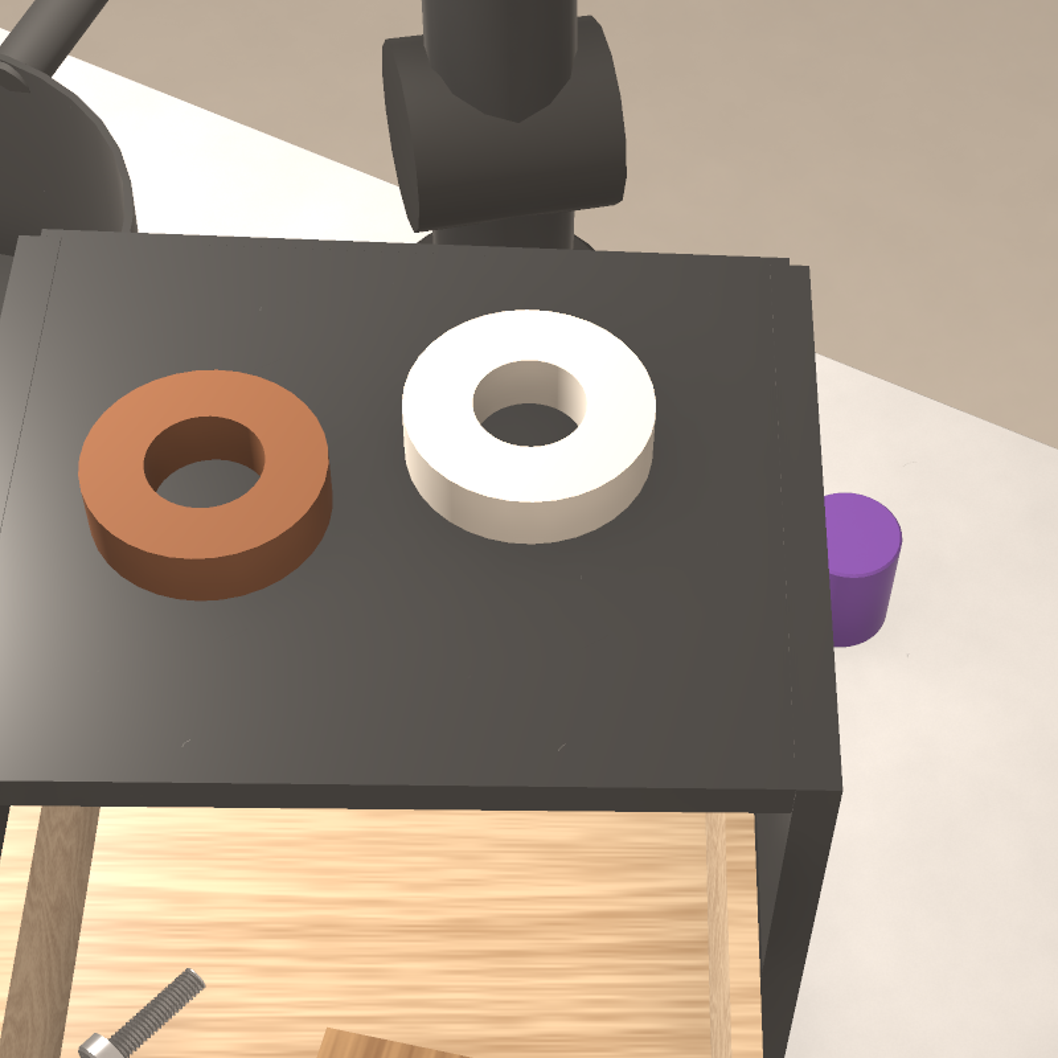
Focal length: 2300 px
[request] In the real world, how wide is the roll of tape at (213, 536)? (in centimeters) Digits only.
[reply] 6.4
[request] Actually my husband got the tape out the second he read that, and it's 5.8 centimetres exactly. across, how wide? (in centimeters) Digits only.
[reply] 5.8
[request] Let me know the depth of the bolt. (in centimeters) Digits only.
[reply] 57.8
